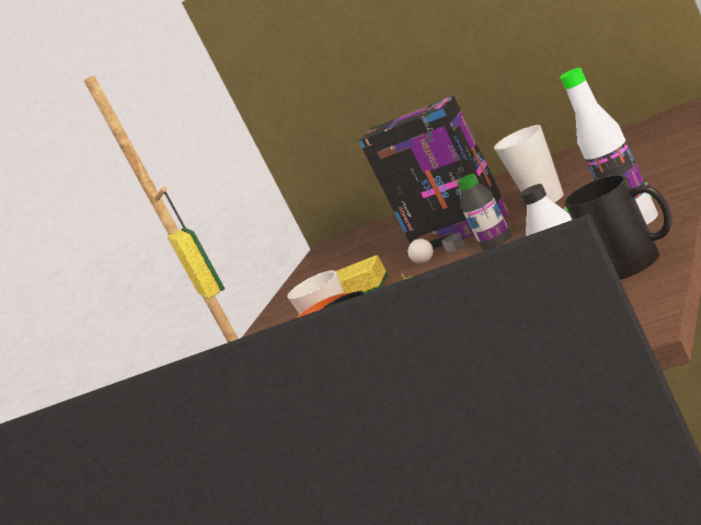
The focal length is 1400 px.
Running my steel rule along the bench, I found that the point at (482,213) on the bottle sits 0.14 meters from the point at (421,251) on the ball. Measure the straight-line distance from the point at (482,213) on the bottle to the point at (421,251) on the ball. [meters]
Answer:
0.14 meters
